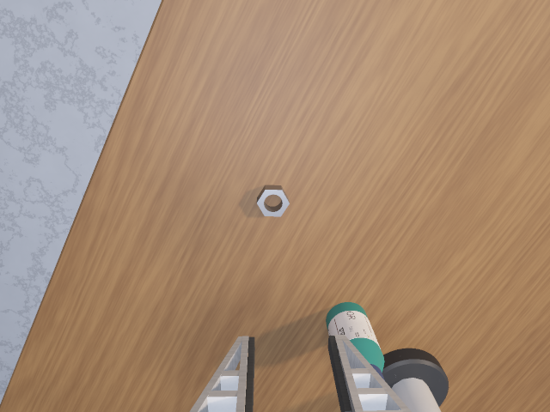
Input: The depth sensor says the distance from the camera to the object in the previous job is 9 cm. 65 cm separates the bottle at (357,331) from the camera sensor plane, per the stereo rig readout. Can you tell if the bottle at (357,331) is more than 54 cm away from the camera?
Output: Yep.
